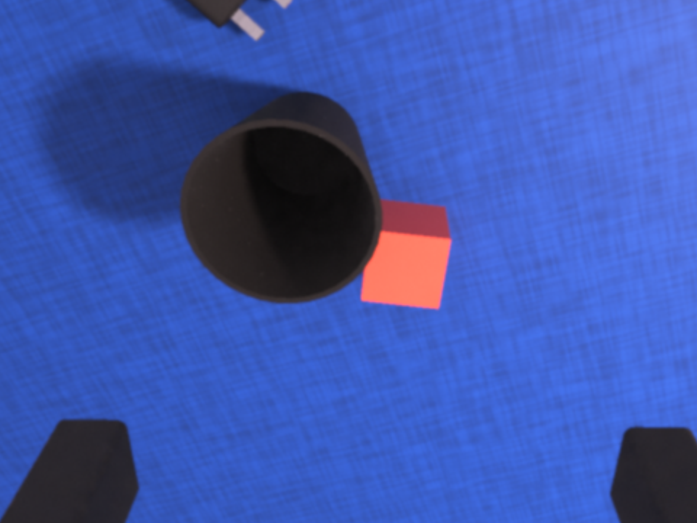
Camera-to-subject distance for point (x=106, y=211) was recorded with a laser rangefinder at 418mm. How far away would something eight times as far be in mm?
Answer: That would be 3344mm.
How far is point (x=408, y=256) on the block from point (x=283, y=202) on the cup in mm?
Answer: Going straight from point (x=408, y=256) on the block to point (x=283, y=202) on the cup covers 77mm.
